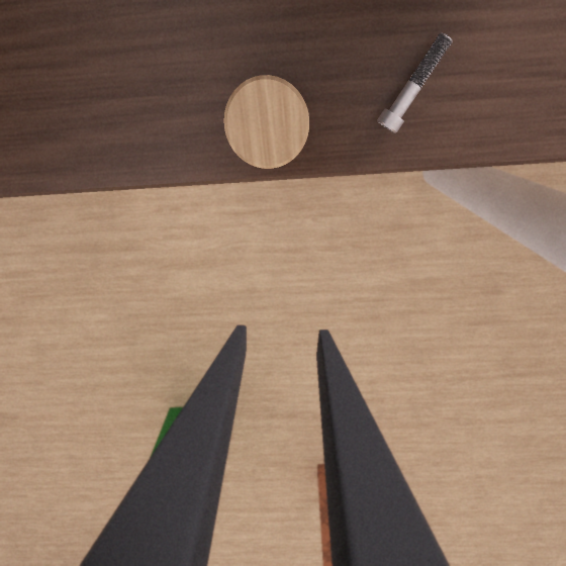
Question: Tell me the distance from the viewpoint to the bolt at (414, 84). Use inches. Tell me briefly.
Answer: Maybe 5.2 in.

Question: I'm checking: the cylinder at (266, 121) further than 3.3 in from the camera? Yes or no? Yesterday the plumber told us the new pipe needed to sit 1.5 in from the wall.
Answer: Yes.

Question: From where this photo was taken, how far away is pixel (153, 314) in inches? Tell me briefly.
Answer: 46.3 in from the camera.

